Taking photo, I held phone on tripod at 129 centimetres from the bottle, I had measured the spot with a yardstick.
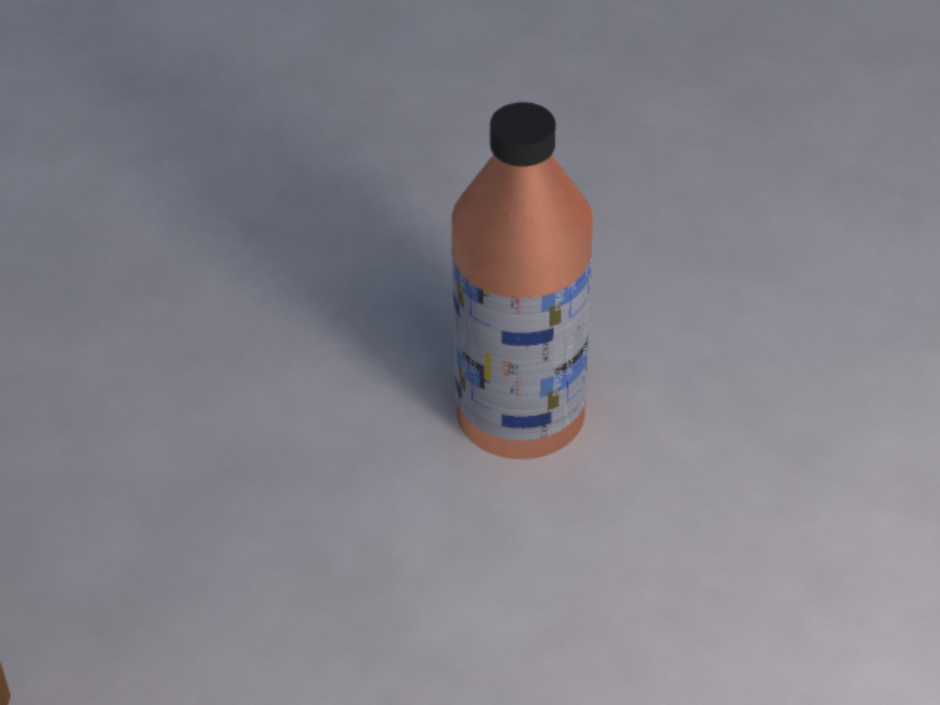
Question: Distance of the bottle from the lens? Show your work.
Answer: Depth ≈ 129.0 cm (from the question)
Answer: 129.0 cm
